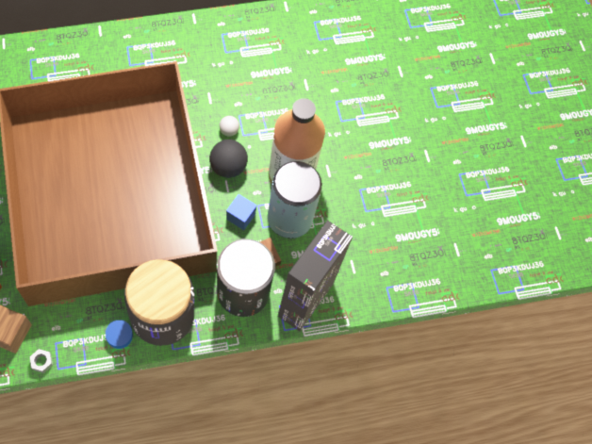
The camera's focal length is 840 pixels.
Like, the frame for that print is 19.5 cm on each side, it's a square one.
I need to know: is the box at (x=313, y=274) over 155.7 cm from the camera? No
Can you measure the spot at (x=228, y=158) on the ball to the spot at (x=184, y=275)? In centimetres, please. 21.1 cm
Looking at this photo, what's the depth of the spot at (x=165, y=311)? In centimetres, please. 103.9 cm
